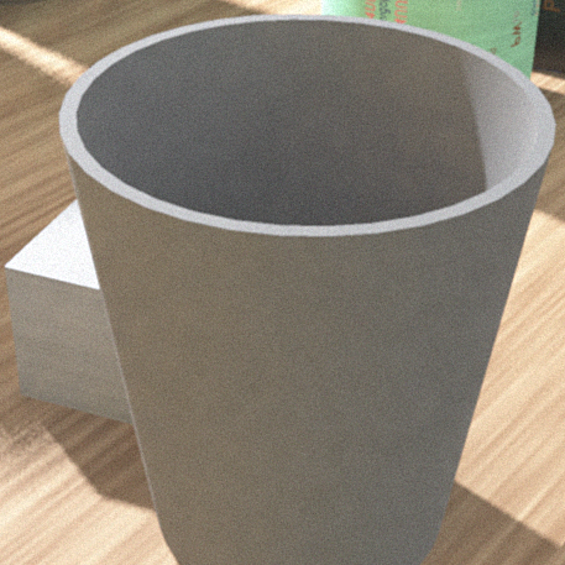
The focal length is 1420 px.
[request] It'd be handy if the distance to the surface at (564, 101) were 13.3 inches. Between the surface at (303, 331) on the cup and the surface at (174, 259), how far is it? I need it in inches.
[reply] about 1 inch
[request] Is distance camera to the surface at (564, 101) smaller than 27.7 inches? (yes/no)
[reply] yes
